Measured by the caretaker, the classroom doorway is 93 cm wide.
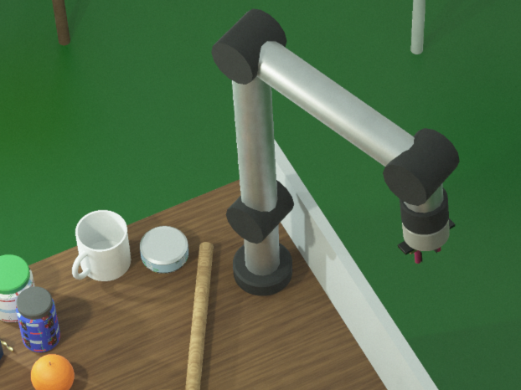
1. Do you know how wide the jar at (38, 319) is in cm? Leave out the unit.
6
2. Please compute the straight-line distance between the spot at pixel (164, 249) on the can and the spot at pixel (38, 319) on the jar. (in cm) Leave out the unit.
29
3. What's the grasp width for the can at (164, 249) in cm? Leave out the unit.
8
